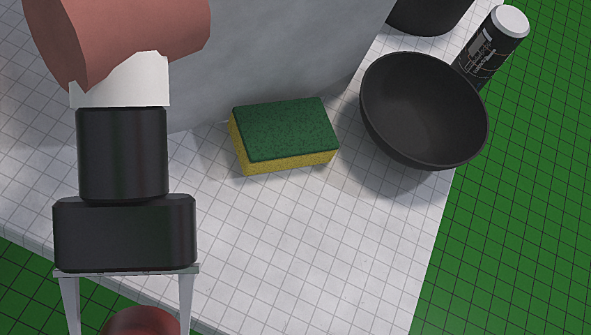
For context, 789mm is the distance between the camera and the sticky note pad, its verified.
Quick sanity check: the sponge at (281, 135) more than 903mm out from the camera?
No

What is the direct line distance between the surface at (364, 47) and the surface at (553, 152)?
It's about 1511mm.

